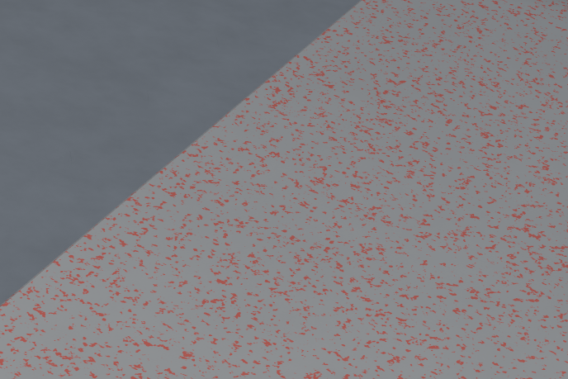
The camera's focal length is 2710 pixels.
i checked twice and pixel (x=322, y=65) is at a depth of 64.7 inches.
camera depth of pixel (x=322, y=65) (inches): 64.7
